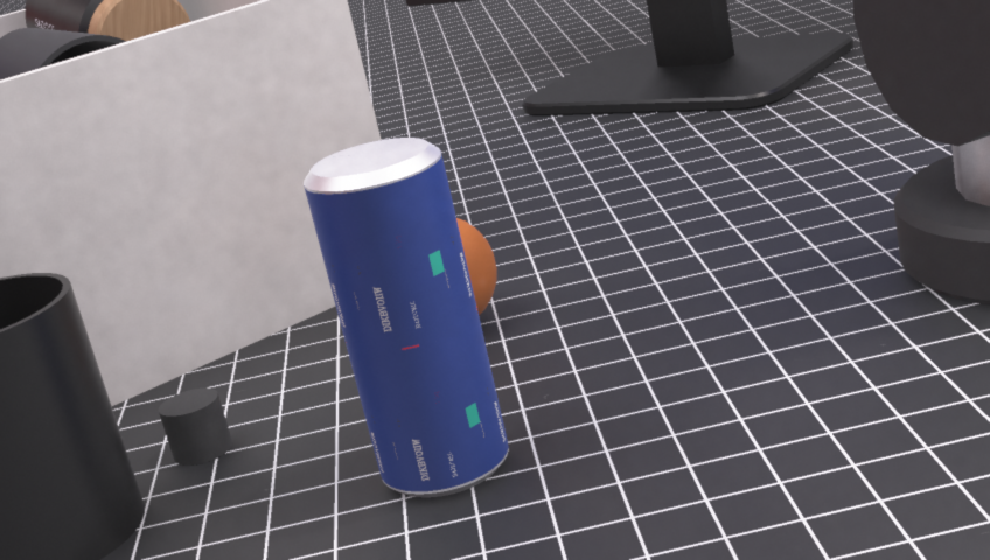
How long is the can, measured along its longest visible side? About 0.139 metres.
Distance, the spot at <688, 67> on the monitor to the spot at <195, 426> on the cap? About 0.598 metres.
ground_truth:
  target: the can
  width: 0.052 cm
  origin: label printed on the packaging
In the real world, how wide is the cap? About 0.026 metres.
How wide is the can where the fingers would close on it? It looks closer to 0.052 metres, so I'd double-check that 0.052 cm.
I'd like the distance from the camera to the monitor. About 1.105 metres.
